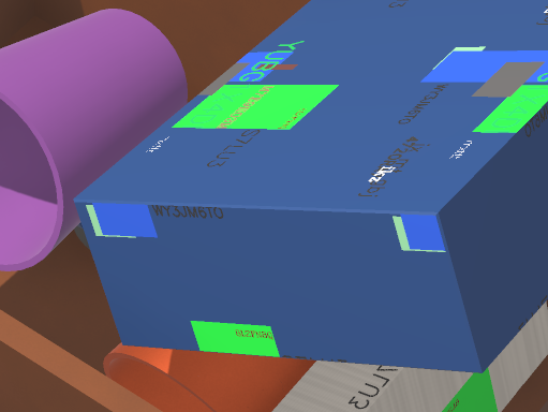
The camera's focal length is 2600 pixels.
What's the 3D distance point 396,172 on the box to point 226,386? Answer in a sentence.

They're about 161 millimeters apart.

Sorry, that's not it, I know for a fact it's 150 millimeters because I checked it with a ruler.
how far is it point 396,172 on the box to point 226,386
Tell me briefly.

150 millimeters, going by the figure you gave.

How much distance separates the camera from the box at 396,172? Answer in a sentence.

That's 851 millimeters.

